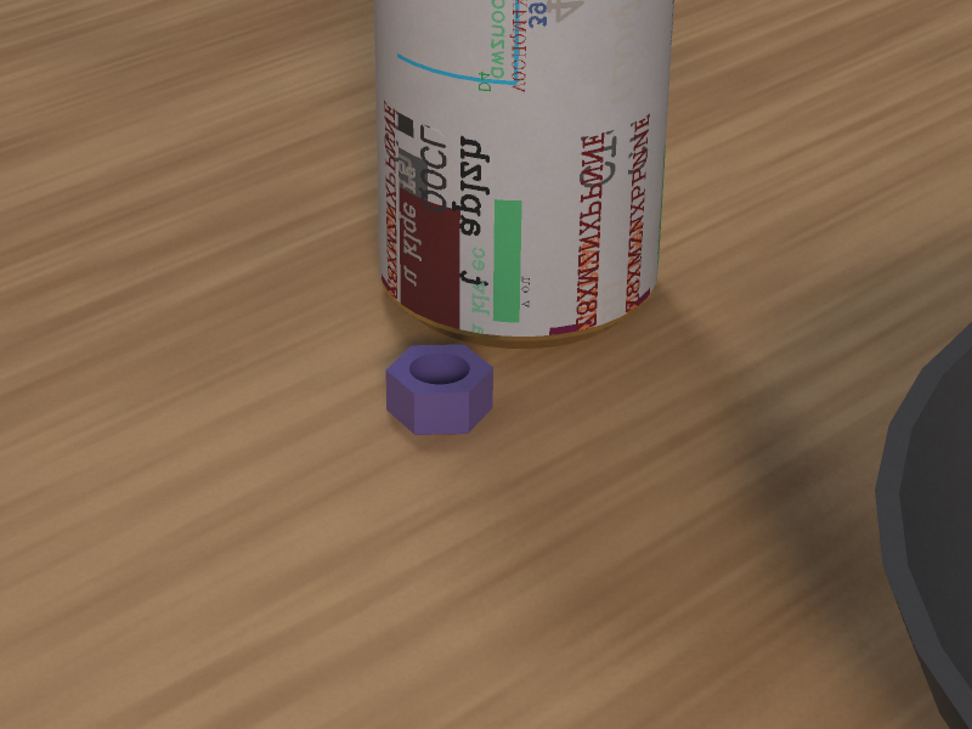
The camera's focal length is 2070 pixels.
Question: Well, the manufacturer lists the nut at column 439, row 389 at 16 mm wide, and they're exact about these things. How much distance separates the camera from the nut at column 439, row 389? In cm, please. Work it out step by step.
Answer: Actual size = 1.6 cm (given)
Endpoints: (386, 389), (492, 389)
Apparent size = 492 - 386 = 106 px
Depth = focal length * actual size / apparent size = 2070 * 1.6 / 106 = 31.2 cm
